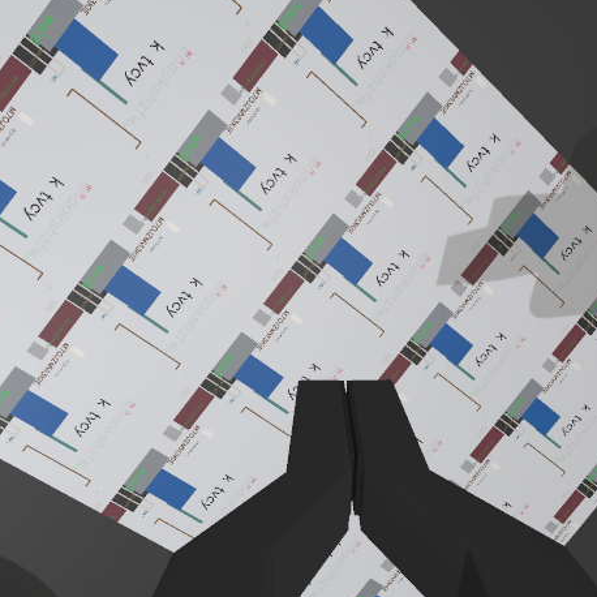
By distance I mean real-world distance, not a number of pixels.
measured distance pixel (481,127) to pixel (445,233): 40 mm
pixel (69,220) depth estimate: 155 mm
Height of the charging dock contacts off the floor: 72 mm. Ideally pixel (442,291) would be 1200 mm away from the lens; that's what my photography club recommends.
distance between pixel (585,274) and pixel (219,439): 158 mm
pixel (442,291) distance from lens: 177 mm
